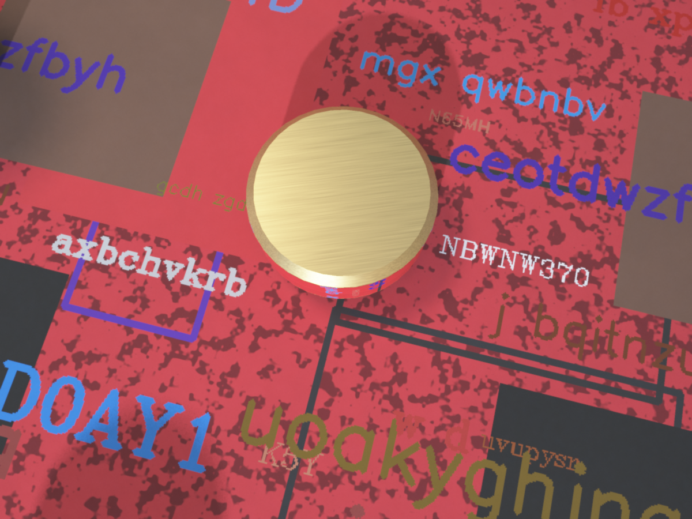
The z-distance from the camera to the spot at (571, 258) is 275 mm.
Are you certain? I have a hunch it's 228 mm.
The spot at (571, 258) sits 275 mm from the camera.
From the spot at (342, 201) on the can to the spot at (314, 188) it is 13 mm.
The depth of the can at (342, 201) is 245 mm.
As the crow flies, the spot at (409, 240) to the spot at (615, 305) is 109 mm.
